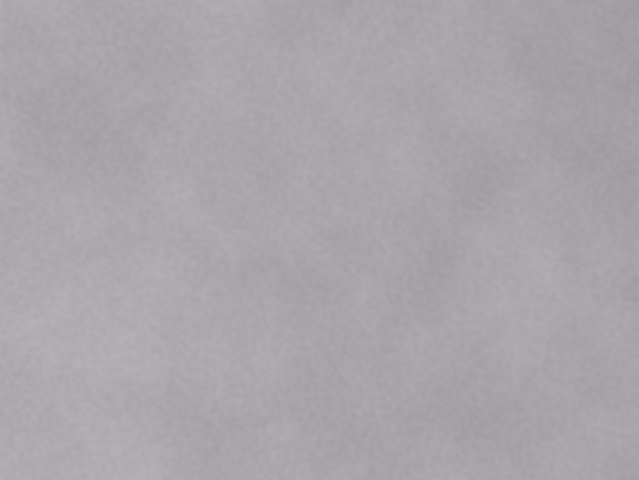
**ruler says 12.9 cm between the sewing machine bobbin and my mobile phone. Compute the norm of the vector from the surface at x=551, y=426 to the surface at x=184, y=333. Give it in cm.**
5.4 cm

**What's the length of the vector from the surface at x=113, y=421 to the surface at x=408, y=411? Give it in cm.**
4.4 cm

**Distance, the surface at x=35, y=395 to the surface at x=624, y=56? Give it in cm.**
11.3 cm

